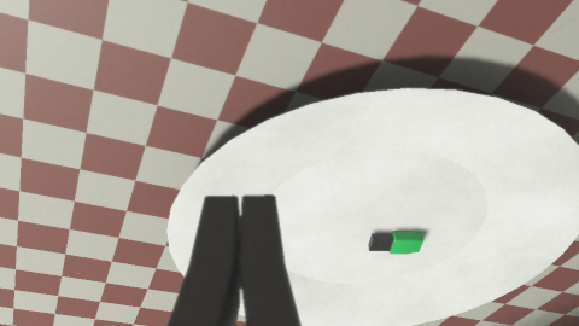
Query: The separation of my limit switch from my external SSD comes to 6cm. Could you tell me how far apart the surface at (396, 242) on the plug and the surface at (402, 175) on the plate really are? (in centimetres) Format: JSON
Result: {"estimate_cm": 5}
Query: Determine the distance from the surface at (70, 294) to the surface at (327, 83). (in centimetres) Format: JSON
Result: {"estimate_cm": 24}
